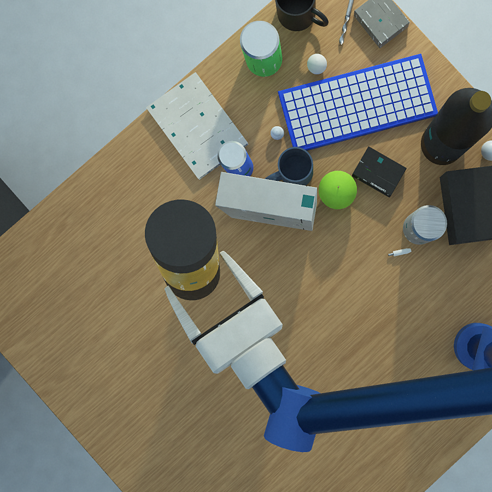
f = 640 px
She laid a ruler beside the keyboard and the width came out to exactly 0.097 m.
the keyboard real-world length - 0.222 m
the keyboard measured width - 0.097 m
